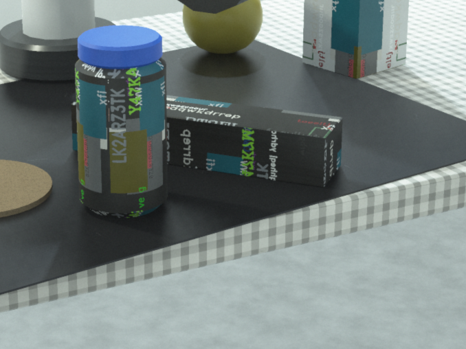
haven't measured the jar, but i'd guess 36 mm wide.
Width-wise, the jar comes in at 60 mm.
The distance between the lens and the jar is 816 mm.
